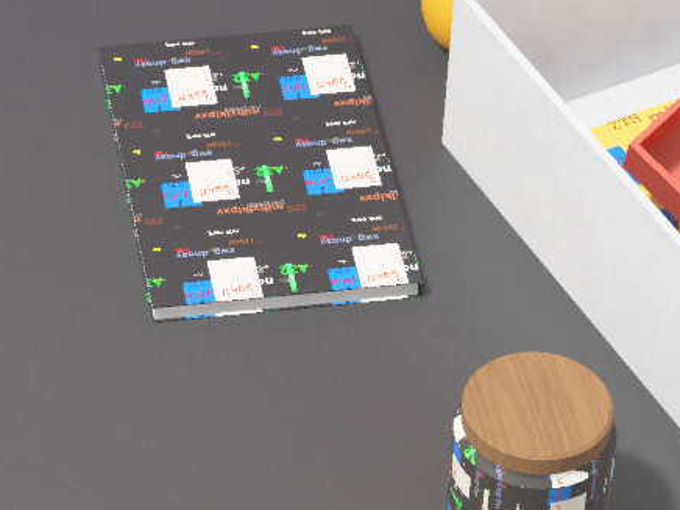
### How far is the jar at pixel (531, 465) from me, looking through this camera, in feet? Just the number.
6.6

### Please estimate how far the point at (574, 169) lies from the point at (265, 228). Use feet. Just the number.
0.6

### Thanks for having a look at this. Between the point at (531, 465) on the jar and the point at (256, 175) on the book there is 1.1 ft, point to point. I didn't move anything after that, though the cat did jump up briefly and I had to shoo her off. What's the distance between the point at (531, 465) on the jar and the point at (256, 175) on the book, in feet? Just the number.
1.1

